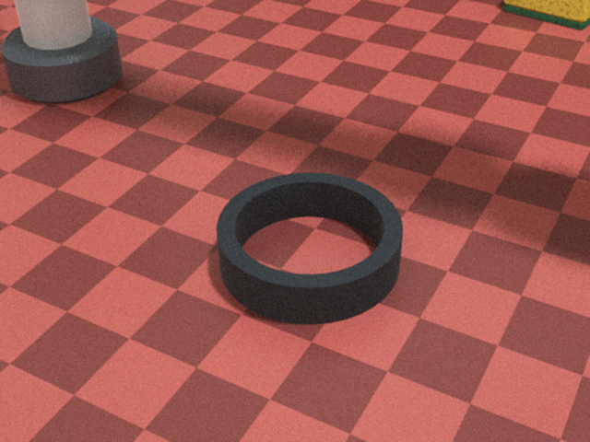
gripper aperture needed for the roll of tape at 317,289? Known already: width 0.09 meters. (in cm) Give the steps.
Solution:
Real size ≈ 9.0 cm (your figure)
So the width is 9.0 cm.
